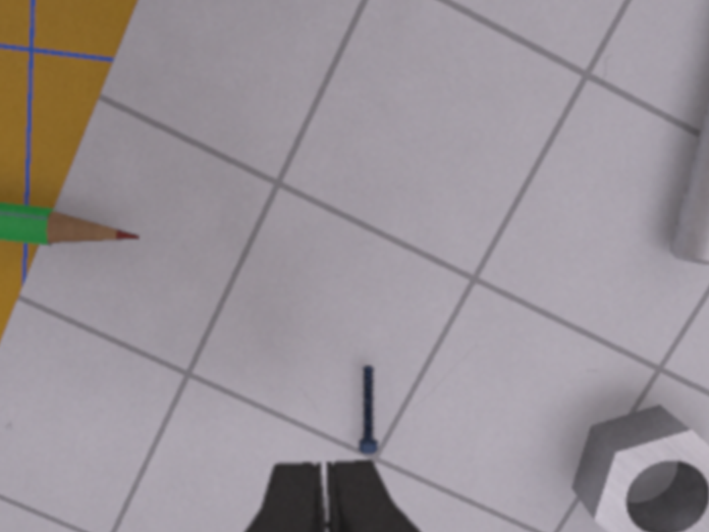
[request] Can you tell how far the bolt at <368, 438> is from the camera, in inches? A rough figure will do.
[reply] roughly 8 inches
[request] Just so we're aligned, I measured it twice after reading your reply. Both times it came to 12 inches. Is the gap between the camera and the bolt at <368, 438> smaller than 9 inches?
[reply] nope
